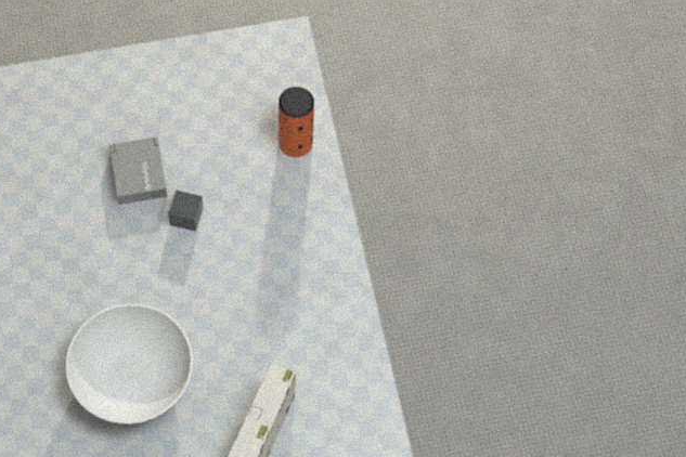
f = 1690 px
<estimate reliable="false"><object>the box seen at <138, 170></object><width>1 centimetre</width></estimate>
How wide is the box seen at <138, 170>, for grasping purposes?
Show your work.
Distance ~ 252.3 cm
Edges: (114, 174), (161, 166)
Size in the image = sqrt((161 - 114)**2 + (174 - 166)**2) = 48 px
Actual size = distance * size in the image / focal length = 252.3 * 48 / 1690 = 7.2 cm
